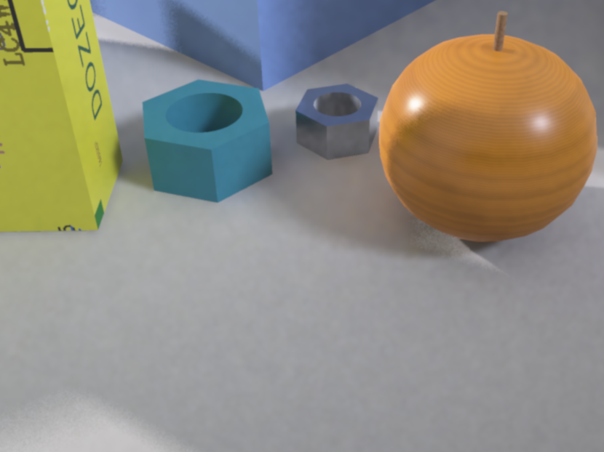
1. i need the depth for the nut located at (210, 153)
Approximately 222 millimeters
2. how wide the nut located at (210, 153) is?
Approximately 38 millimeters
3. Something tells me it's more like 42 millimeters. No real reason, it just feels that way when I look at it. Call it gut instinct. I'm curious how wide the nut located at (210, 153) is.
Approximately 38 millimeters
